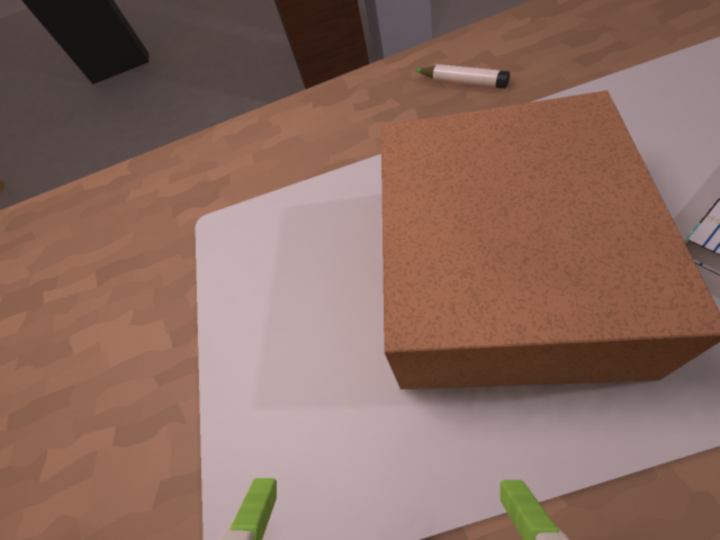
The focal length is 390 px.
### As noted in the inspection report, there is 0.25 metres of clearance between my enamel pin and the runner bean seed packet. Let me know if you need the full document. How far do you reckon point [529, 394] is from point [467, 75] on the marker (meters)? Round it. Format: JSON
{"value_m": 0.3}

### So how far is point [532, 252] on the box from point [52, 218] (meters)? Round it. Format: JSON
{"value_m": 0.47}

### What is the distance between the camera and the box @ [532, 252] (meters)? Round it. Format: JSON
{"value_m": 0.2}

